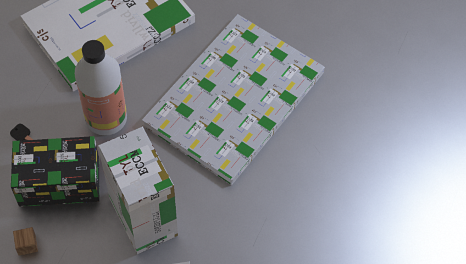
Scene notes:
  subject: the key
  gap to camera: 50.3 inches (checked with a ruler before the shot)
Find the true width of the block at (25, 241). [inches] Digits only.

1

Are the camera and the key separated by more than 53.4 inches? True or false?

False

